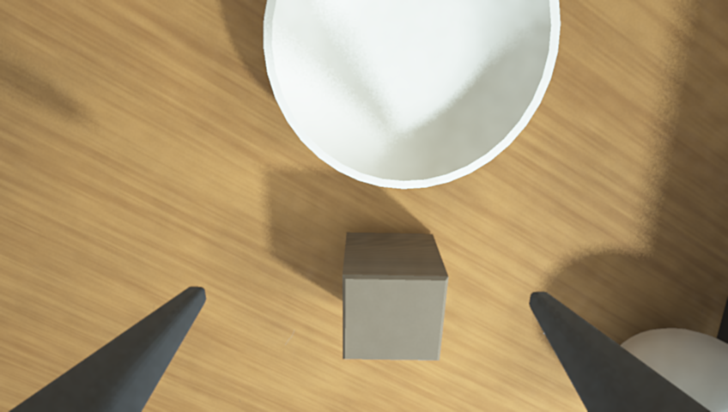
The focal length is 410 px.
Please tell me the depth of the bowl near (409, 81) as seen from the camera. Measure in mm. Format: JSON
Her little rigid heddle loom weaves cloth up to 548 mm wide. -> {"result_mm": 167}
